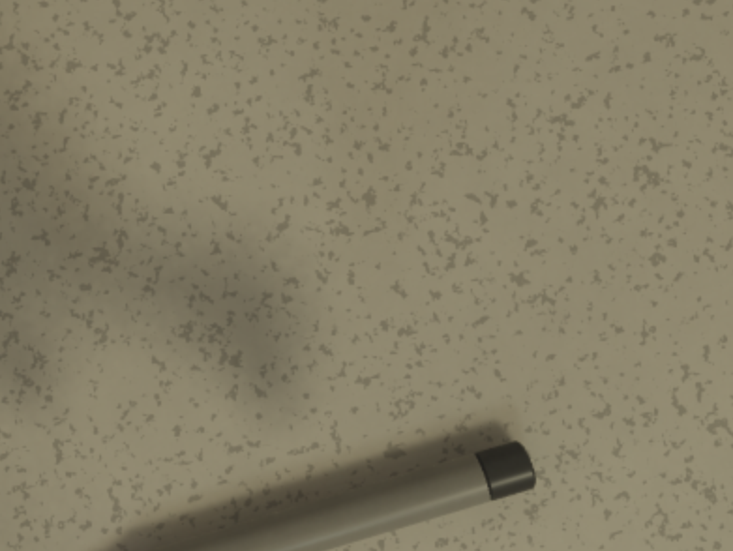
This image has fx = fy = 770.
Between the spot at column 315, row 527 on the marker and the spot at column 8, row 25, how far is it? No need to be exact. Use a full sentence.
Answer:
The Euclidean distance from the spot at column 315, row 527 on the marker to the spot at column 8, row 25 measures 0.18 m.
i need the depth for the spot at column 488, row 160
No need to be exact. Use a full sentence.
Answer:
The camera is separated from the spot at column 488, row 160 by 0.25 m.
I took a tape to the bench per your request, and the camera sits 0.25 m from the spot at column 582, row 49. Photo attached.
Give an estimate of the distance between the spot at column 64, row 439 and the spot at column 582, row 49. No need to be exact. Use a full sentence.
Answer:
Taking depth into account, the spot at column 64, row 439 and the spot at column 582, row 49 are 0.2 m apart.
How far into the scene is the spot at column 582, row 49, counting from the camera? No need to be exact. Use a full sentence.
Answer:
Relative to the camera, the spot at column 582, row 49 sits at a depth of 0.25 m.
